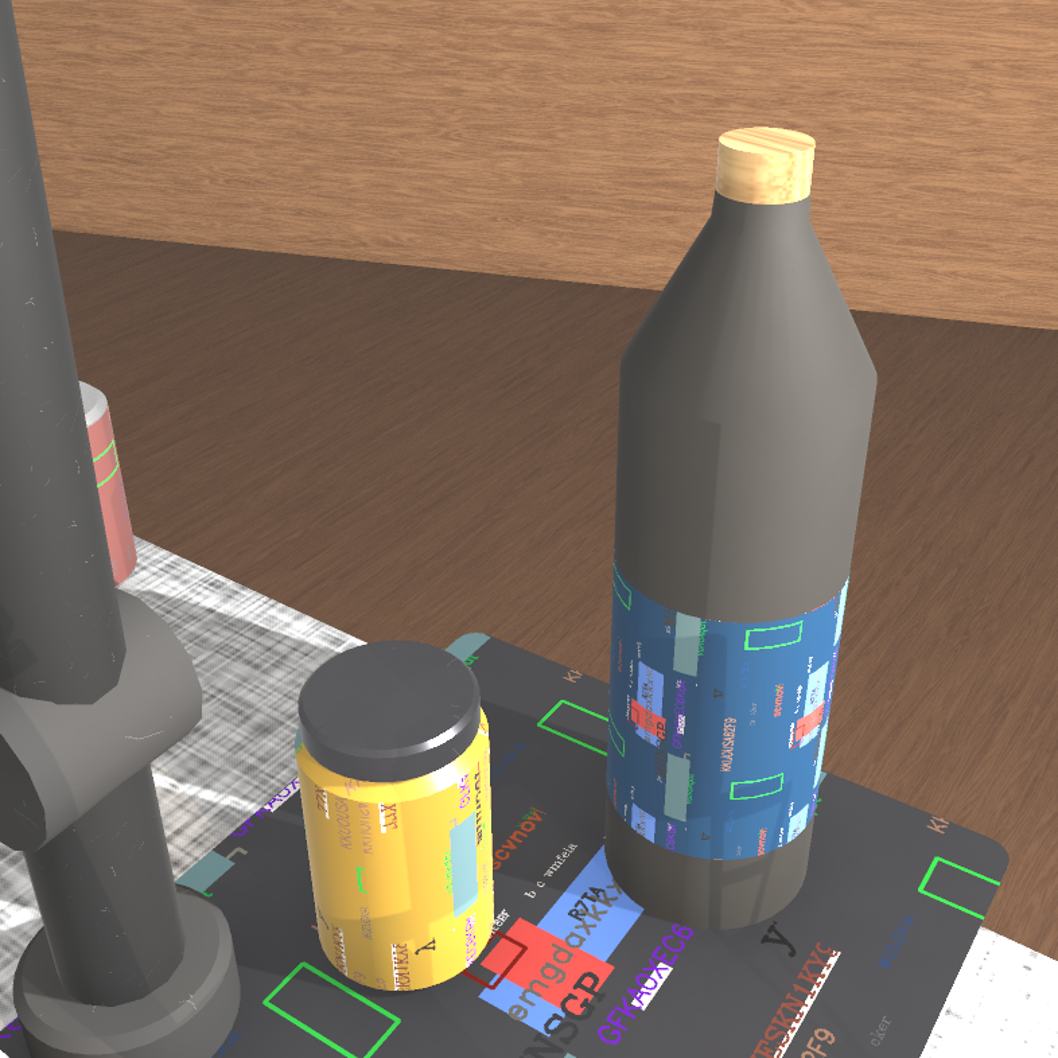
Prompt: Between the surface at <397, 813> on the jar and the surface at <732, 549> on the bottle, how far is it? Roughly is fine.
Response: Straight line: 15 centimeters.

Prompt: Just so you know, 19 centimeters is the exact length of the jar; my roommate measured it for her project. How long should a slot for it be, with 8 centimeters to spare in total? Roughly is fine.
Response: It works out to 27 centimeters.

